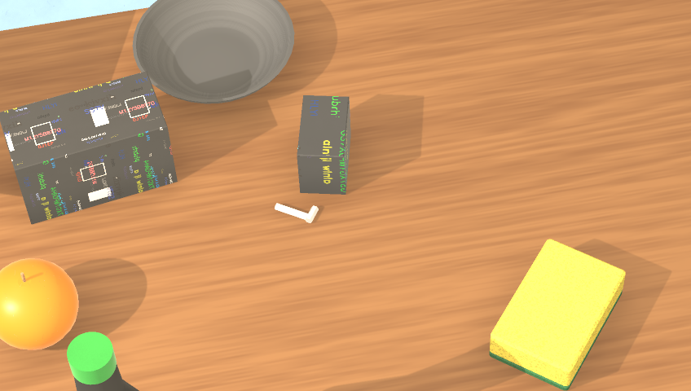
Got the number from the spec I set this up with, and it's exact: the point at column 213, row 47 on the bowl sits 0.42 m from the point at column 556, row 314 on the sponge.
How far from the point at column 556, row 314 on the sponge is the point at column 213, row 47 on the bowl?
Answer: 0.42 m
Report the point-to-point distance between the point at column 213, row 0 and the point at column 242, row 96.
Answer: 0.13 m
